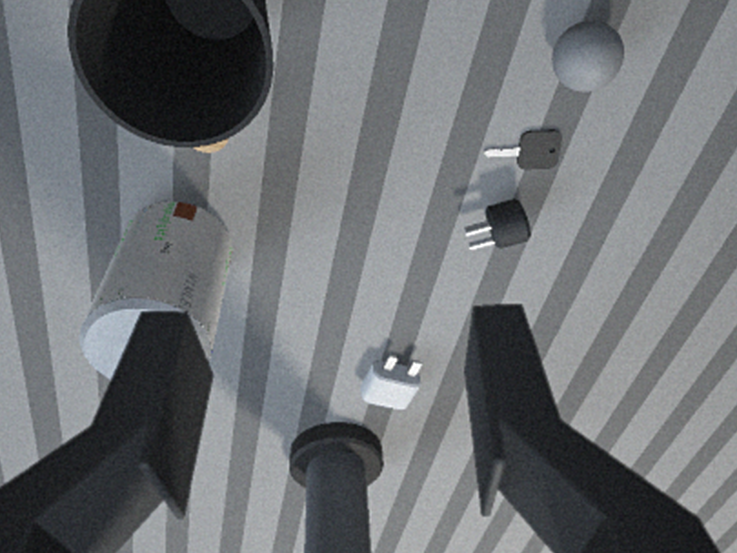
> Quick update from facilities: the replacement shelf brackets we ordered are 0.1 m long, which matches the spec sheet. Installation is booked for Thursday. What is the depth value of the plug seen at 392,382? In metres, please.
~0.514 m
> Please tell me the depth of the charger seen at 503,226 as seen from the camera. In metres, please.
~0.413 m
